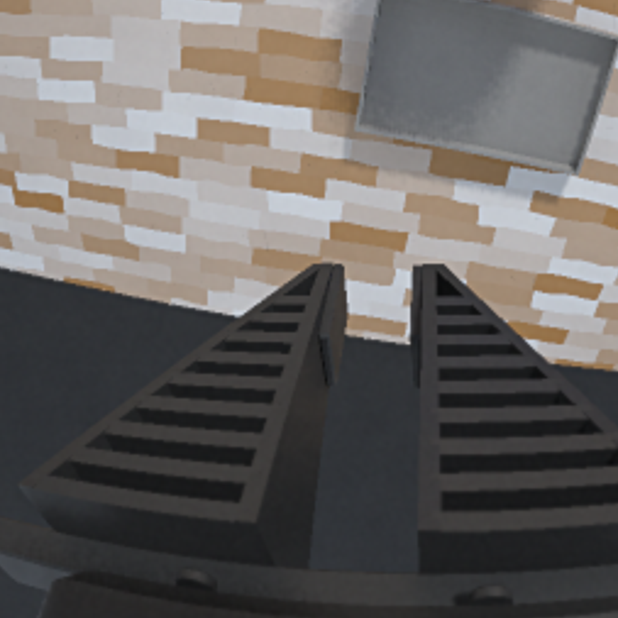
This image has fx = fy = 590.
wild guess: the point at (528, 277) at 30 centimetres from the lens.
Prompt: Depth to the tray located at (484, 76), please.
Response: Roughly 28.8 centimetres from the viewpoint.

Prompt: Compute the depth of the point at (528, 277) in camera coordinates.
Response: Roughly 36.4 centimetres from the viewpoint.

